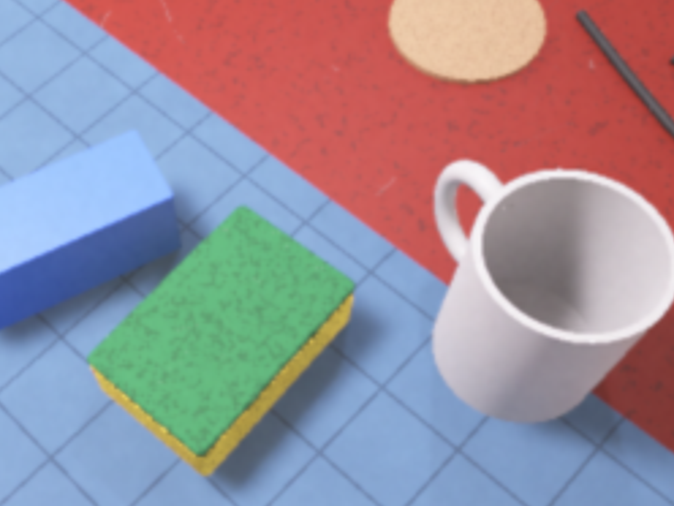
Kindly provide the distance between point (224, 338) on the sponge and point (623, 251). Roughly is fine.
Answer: About 0.18 m.
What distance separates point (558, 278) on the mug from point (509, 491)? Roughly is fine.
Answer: About 0.11 m.
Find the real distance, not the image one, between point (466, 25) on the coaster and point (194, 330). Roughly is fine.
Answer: About 0.27 m.
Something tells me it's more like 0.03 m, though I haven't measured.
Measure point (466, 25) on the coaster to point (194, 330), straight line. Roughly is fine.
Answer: About 0.27 m.
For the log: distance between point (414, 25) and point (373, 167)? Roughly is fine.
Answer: About 0.11 m.
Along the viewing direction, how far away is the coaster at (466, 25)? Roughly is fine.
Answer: About 0.54 m.
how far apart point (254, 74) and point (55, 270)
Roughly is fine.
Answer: About 0.18 m.
